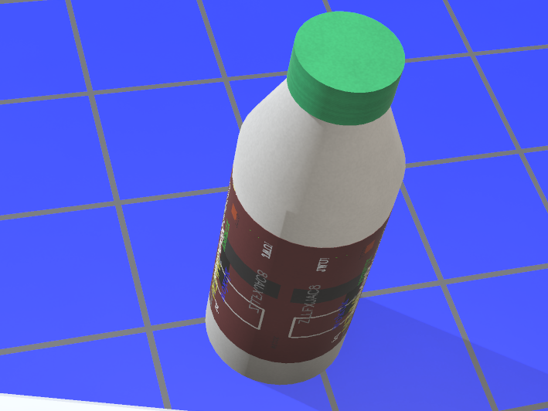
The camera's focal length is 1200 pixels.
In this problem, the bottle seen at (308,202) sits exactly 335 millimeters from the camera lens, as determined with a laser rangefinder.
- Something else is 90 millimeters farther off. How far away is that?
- It works out to 425 millimeters.
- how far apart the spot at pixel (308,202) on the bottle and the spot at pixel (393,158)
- It comes to 28 millimeters.
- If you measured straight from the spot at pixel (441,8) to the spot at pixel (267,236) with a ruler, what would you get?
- 227 millimeters
